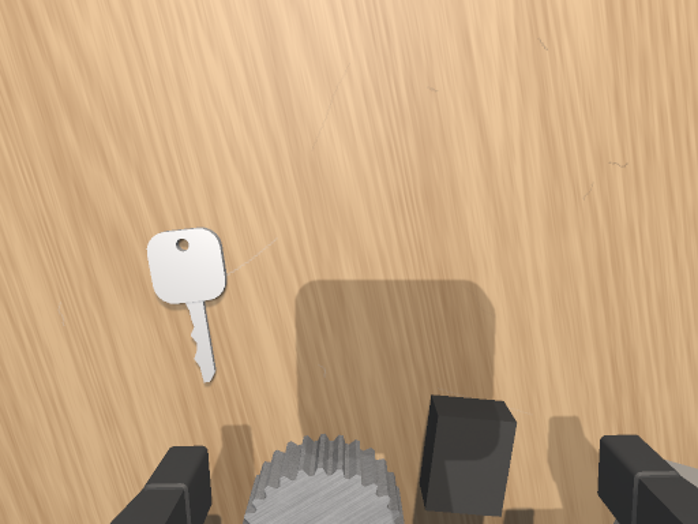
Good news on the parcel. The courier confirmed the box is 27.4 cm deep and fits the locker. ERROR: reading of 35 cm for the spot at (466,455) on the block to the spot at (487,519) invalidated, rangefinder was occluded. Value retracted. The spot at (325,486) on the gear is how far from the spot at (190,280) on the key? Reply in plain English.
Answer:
Roughly 7.4 cm.
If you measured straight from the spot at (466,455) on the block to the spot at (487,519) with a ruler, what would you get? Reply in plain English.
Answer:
3.8 cm
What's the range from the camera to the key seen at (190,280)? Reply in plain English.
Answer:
16.6 cm from the camera.
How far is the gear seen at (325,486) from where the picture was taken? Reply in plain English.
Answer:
16.1 cm, roughly.
